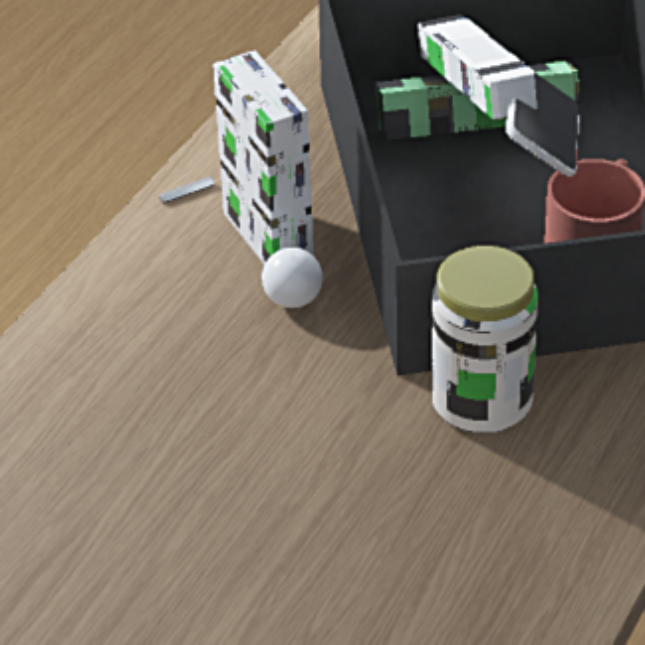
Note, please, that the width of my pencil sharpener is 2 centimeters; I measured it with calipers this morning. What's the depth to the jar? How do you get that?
Real span ~ 7.8 cm
Endpoints: (433, 339), (534, 339)
Apparent span = 534 - 433 = 101 px
Focal length ~ 2210 px
Distance = focal length * real span / apparent span = 2210 * 7.8 / 101 = 170.7 cm
